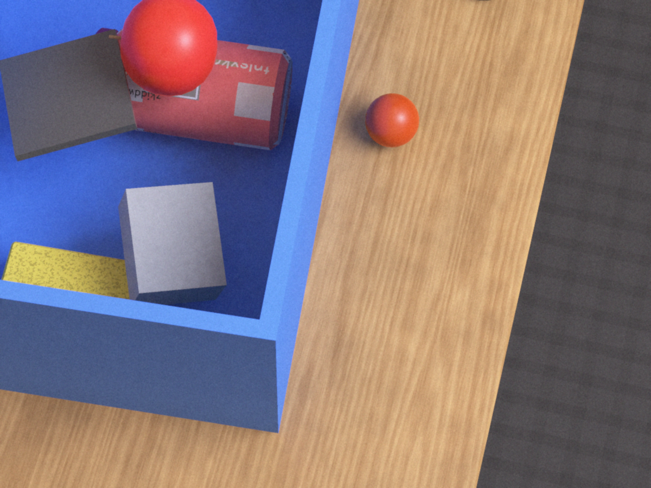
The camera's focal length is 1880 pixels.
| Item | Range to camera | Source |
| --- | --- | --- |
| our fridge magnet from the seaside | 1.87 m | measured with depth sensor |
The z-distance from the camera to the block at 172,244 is 1.36 m.
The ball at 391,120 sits 1.47 m from the camera.
